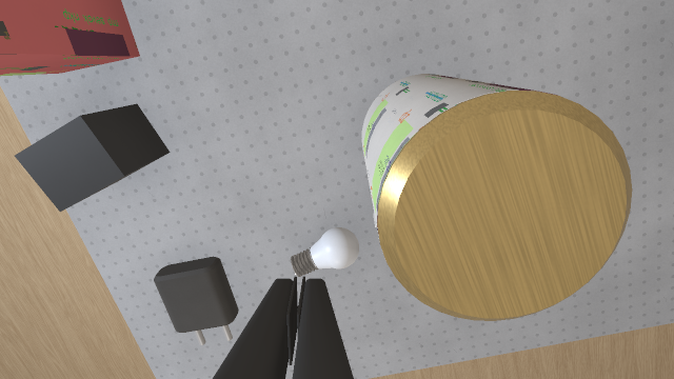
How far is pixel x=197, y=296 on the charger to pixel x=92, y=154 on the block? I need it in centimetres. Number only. 10.3
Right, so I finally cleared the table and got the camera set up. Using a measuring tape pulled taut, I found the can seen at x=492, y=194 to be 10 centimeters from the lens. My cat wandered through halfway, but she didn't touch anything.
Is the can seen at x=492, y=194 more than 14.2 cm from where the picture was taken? No
